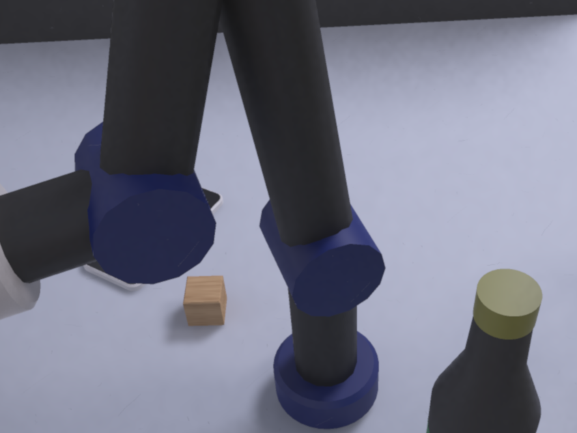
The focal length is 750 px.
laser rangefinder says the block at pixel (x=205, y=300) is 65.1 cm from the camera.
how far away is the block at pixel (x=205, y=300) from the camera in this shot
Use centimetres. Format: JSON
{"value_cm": 65.1}
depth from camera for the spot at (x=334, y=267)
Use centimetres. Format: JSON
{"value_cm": 47}
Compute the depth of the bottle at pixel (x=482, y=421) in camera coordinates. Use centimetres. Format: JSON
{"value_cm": 40.3}
